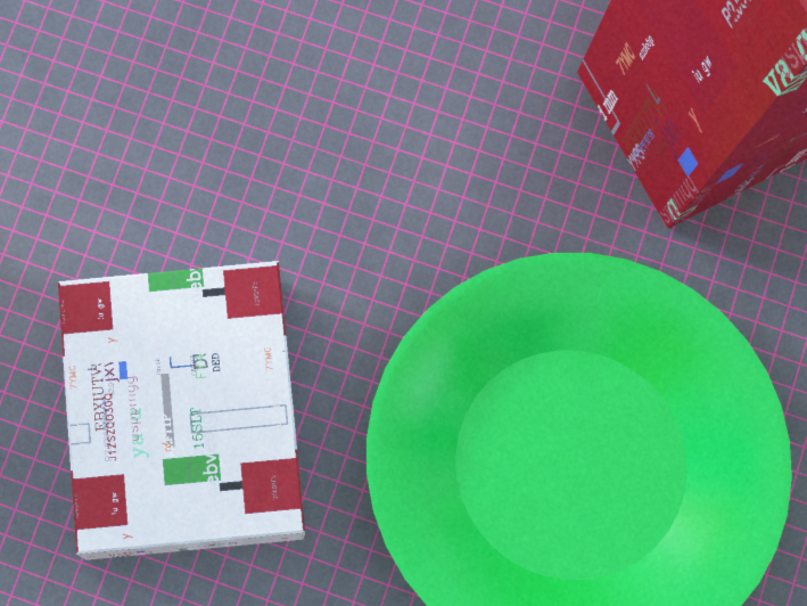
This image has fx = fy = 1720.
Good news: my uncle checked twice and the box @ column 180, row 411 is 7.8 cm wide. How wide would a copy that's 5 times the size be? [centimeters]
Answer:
39 cm
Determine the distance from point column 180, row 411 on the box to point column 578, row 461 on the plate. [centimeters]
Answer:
14.4 cm
